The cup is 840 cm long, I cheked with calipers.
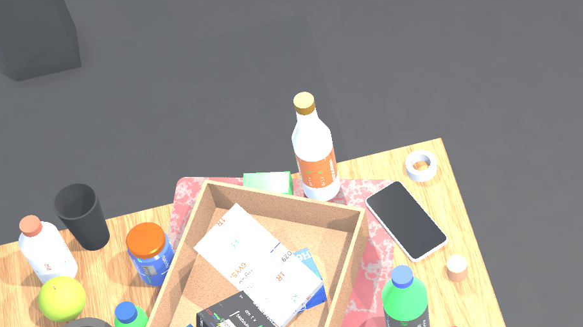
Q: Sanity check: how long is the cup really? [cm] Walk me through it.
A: 840 cm can't be right, so I'll go by the picture.
Distance from the camera ≈ 187.5 cm
Edges: (69, 183), (91, 250)
Size in pixels = √((91 − 69)² + (250 − 183)²) = 71 px
Focal length ≈ 1210 px
Physical size = distance from the camera × size in pixels / focal length = 187.5 × 71 / 1210 = 11.0 cm
